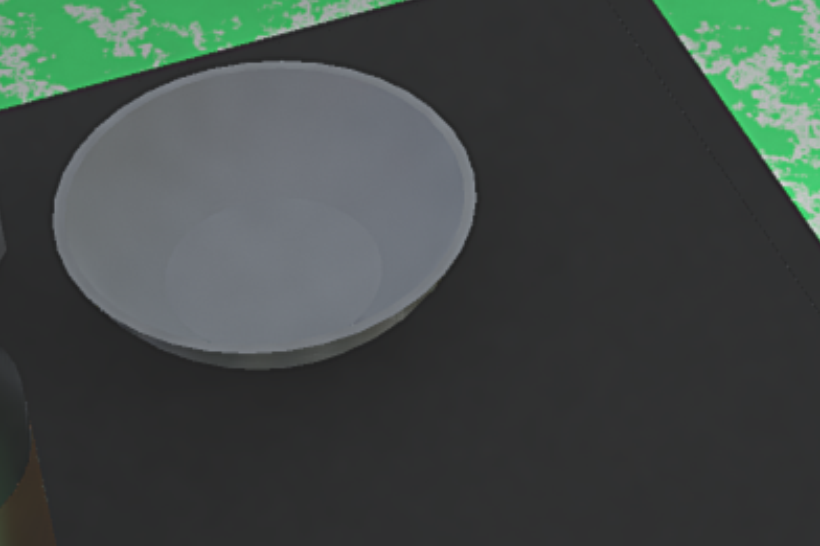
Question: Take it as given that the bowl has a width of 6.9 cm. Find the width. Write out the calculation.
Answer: Physical size = 6.9 cm (given)
Answer: 6.9 cm
